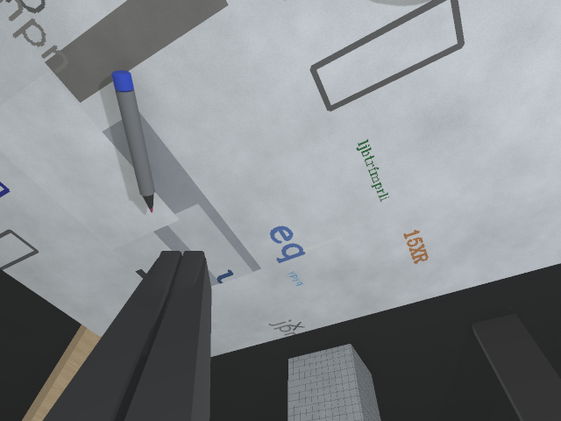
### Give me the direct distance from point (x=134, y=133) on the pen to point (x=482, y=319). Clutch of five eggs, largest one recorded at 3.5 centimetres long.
about 204.6 centimetres

